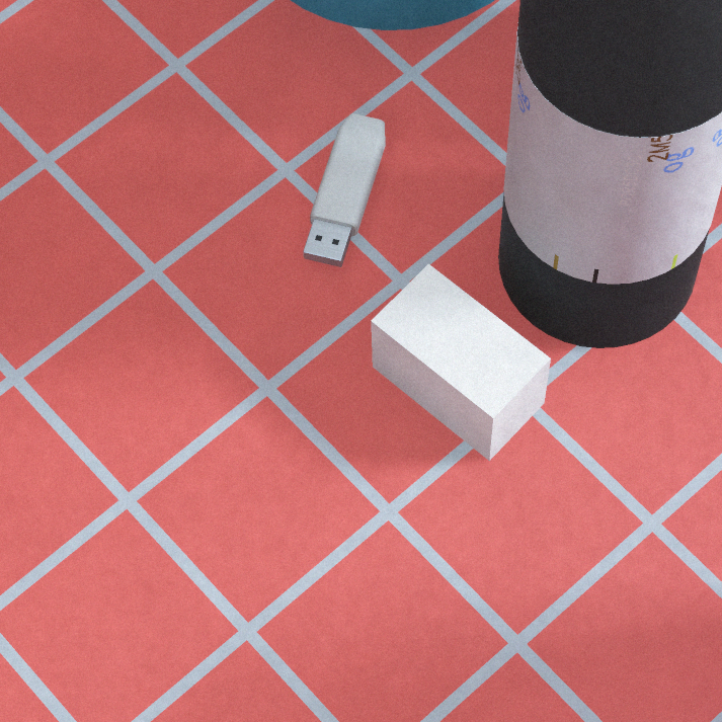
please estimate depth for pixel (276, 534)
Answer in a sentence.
Pixel (276, 534) sits about 0.569 meters away.
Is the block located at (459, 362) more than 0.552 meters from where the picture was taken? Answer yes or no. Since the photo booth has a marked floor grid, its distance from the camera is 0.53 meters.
No
